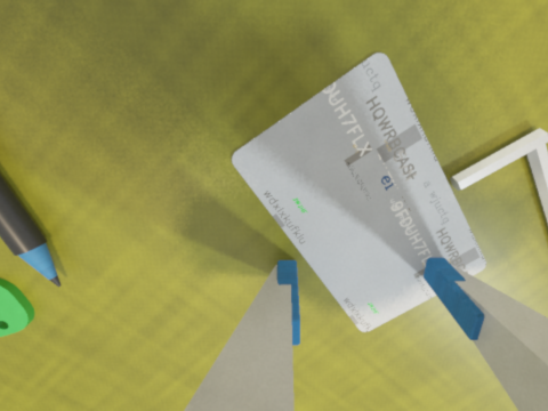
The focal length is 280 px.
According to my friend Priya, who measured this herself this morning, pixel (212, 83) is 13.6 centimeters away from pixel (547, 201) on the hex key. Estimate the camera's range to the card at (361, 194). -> The camera is 10.8 centimeters from the card at (361, 194).
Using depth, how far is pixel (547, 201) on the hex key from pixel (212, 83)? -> 13.6 centimeters
